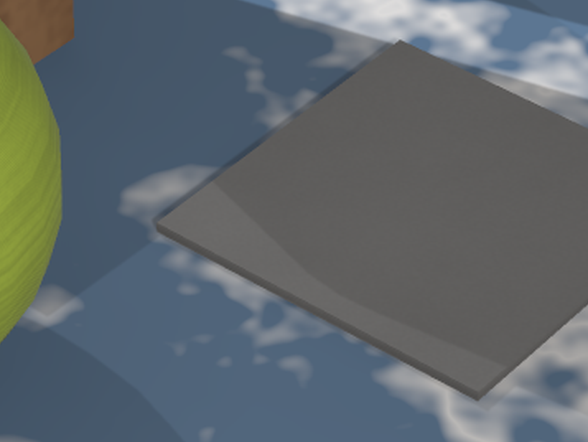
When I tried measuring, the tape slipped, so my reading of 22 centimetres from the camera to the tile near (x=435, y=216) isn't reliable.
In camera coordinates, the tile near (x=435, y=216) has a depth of 59.7 centimetres.
